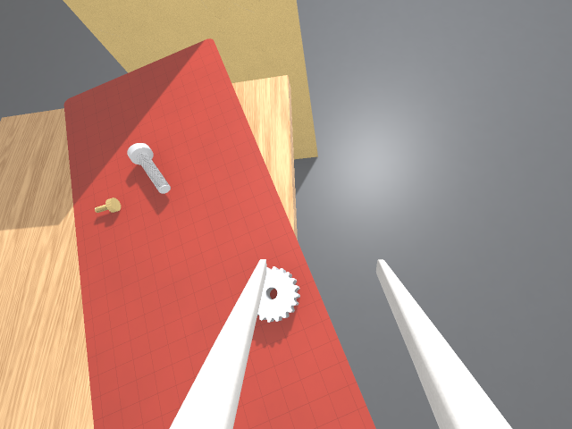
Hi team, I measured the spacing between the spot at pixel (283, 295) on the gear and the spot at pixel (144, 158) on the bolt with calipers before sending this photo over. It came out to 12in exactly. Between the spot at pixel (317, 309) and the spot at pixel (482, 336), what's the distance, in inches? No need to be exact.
44in.

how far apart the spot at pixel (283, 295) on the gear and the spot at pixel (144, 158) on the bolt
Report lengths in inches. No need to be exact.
12in.

